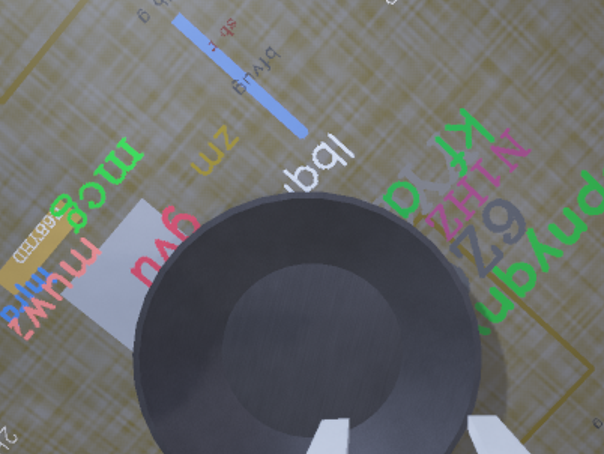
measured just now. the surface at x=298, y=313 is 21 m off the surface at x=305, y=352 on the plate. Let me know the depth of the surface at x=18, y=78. 261 millimeters
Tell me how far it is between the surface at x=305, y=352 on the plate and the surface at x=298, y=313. That 21 m doesn't fit this picture. I'd estimate 21 millimeters.
